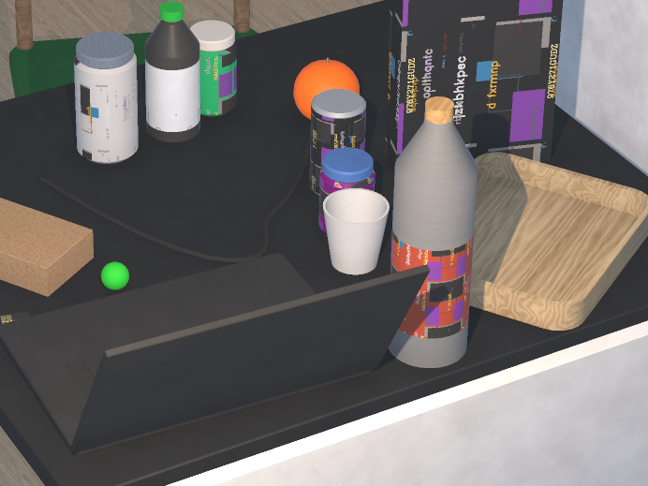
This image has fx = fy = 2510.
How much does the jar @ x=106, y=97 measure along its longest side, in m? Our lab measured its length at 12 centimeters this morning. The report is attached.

0.12 metres

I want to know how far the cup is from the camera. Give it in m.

2.11 metres

